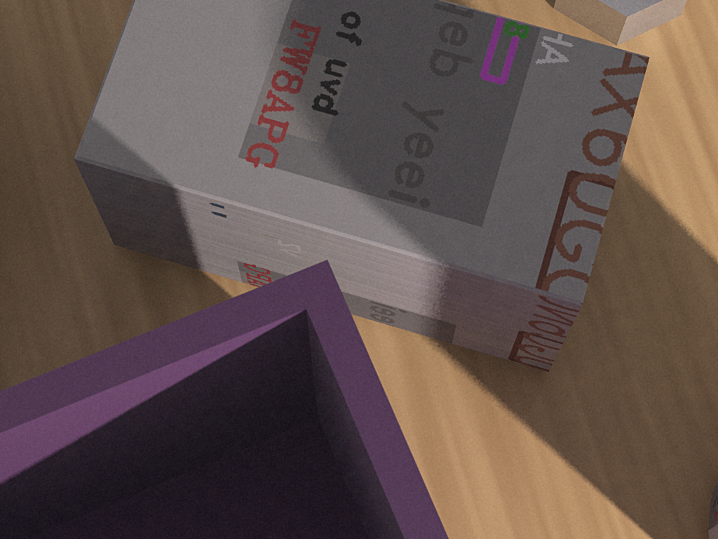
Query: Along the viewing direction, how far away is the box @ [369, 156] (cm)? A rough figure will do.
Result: The depth is 41 centimeters.
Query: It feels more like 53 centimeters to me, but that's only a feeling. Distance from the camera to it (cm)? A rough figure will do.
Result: Its depth is about 41 centimeters.
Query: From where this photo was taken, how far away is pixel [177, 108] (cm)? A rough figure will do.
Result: Estimated at 41 centimeters.
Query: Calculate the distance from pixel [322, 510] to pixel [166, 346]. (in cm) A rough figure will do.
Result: Just about 12 centimeters.
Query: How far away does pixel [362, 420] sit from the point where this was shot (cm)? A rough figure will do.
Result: I'd estimate 34 centimeters.
